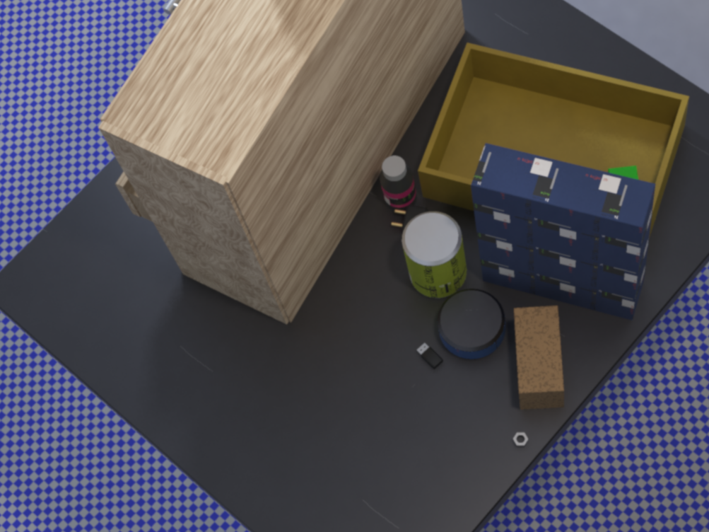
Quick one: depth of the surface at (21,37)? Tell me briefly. Depth: 10.1 ft.
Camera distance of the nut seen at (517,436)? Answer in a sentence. I'd say 6 ft.
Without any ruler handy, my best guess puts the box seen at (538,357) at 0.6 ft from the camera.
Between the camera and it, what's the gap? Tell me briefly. Approximately 5.9 ft.
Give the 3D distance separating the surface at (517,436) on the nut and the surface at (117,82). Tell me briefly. Roughly 4.9 ft in a straight line.
